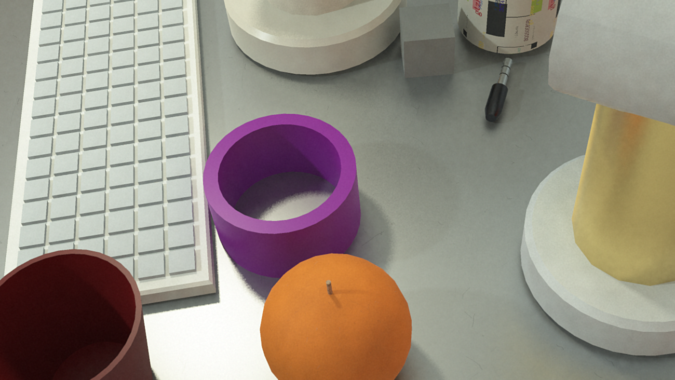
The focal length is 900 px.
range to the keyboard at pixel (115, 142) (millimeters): 616
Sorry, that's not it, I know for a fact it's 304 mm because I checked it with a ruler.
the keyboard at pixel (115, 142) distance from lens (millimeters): 304
